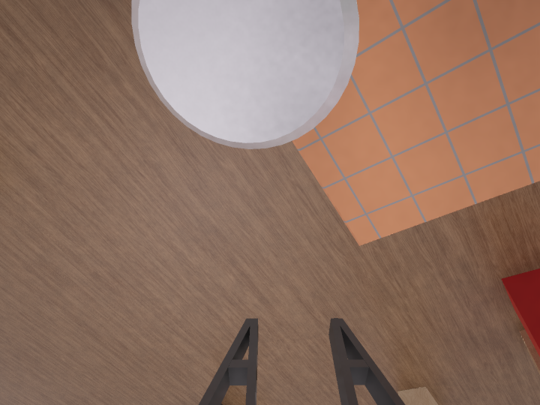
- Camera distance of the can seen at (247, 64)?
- Depth: 98 mm.
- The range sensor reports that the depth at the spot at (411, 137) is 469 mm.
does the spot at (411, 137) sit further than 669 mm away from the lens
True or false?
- False
